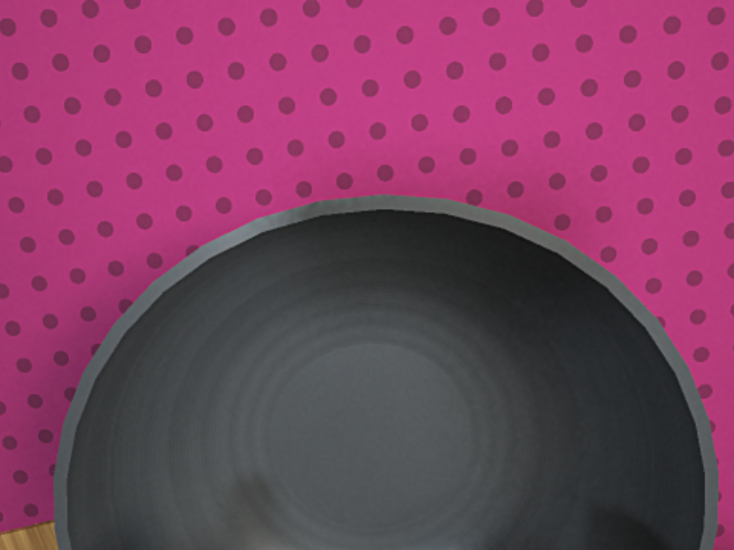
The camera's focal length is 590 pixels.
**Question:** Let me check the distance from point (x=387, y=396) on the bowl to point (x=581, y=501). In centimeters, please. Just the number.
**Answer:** 6.1

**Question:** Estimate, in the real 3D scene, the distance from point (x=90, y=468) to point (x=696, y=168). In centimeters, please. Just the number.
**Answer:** 18.2

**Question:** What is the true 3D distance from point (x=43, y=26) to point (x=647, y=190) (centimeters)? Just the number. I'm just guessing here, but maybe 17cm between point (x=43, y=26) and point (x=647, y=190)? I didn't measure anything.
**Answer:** 17.7

